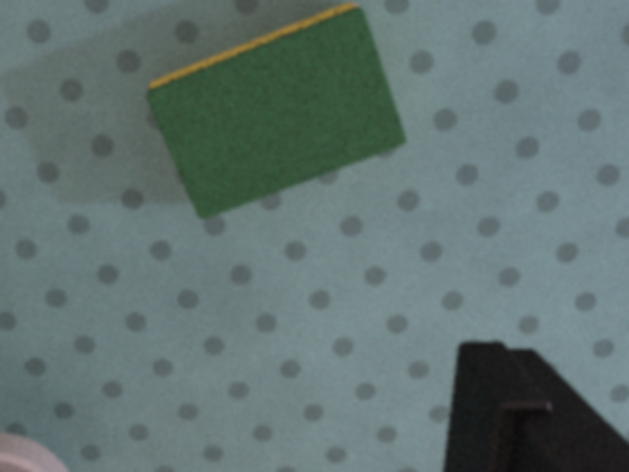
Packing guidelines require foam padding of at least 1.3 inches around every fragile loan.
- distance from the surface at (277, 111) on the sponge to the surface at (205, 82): 1.4 inches
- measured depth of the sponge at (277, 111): 13.9 inches
